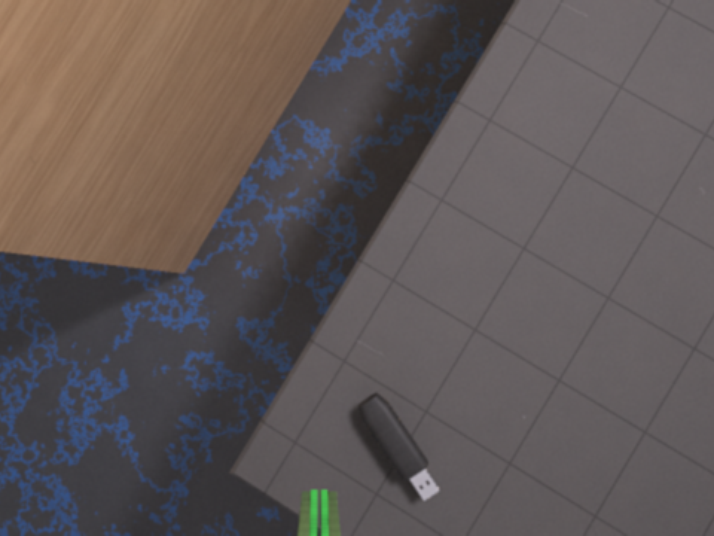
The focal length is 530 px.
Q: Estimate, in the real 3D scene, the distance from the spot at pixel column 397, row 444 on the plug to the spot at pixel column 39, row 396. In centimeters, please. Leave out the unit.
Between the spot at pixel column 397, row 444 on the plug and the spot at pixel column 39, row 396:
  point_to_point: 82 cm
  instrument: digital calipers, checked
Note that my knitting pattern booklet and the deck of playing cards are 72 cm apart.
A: 82
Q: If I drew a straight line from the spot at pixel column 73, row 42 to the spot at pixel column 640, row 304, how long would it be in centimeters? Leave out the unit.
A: 37
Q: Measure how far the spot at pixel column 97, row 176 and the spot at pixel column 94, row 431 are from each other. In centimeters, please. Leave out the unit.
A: 55
